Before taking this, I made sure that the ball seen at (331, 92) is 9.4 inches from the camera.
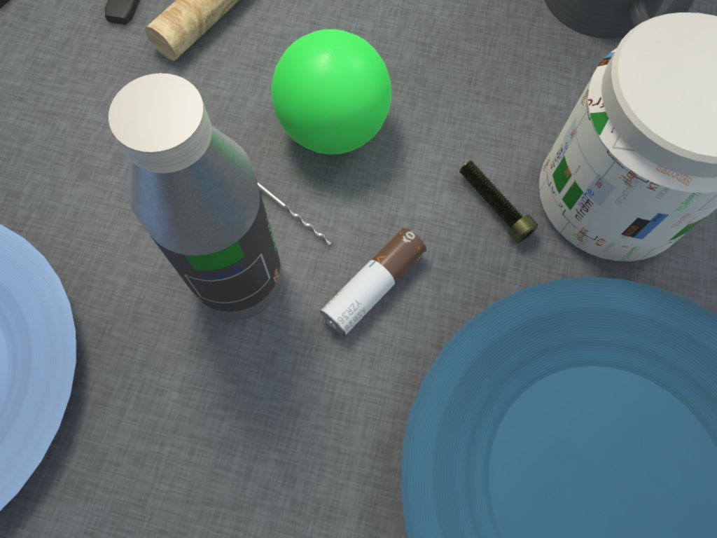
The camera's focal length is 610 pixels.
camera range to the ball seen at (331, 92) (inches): 9.4
